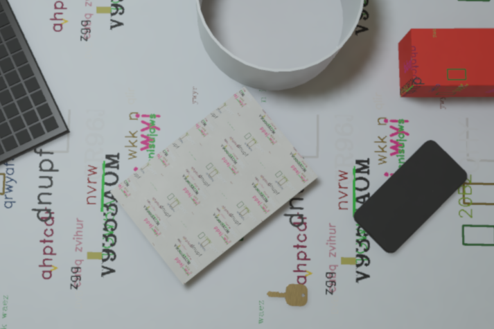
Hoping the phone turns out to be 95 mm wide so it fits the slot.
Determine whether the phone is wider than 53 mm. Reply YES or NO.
YES
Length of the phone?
about 146 mm
